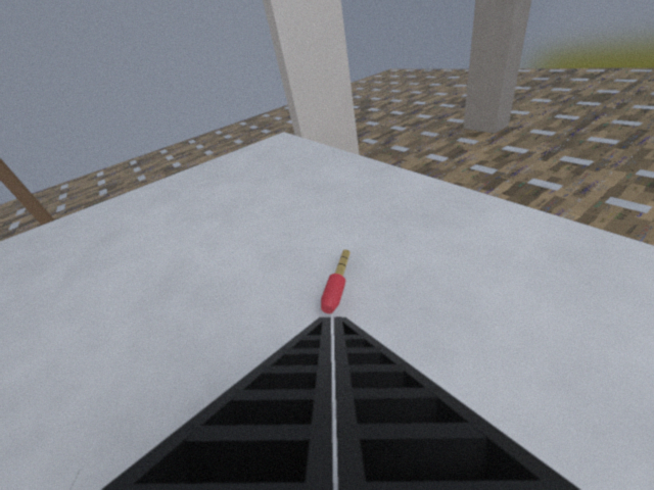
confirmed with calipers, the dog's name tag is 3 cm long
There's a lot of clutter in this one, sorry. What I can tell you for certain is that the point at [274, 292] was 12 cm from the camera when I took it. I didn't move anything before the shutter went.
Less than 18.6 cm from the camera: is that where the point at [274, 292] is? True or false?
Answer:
True.
